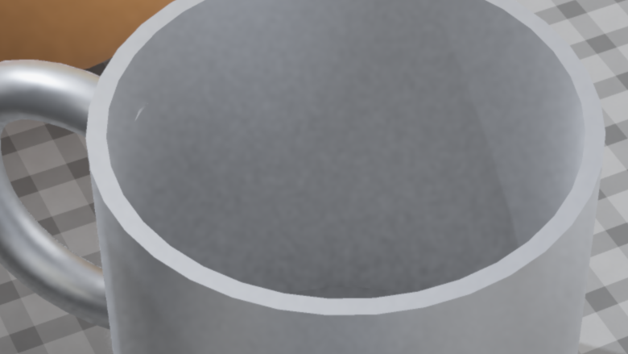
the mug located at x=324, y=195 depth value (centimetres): 36.6
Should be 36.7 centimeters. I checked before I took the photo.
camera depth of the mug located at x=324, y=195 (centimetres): 36.7
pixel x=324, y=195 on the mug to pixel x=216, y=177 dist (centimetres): 2.4
